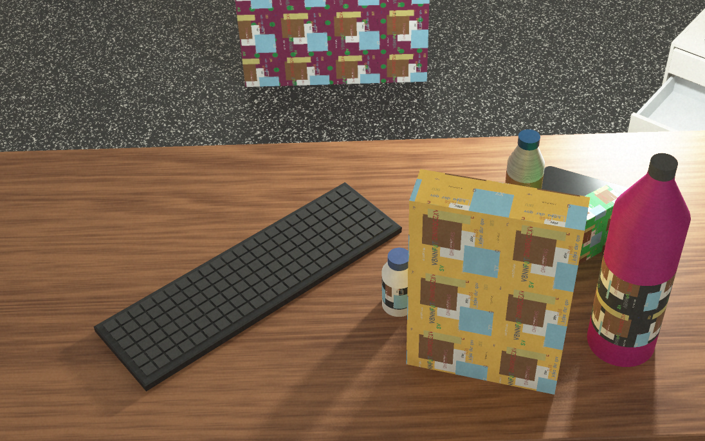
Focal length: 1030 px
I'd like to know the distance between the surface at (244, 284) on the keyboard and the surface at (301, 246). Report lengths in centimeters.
10.5
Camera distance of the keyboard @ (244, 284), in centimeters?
142.4
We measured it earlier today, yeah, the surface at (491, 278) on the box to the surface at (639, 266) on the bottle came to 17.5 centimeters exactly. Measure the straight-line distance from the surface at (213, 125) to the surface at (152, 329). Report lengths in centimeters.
183.2
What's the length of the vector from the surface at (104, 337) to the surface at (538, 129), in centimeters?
198.4
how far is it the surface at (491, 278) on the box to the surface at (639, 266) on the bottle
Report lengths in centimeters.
17.5
